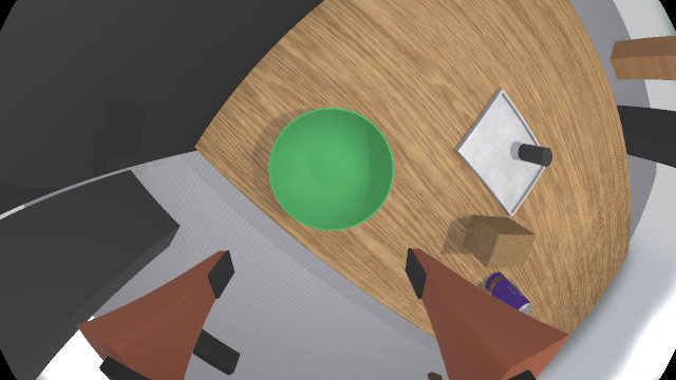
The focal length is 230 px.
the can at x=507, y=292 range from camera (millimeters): 369
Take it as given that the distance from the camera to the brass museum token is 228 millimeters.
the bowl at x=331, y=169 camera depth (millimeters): 370
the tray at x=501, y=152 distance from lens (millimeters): 366
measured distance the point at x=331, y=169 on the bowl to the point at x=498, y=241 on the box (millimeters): 303
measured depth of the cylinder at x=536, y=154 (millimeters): 315
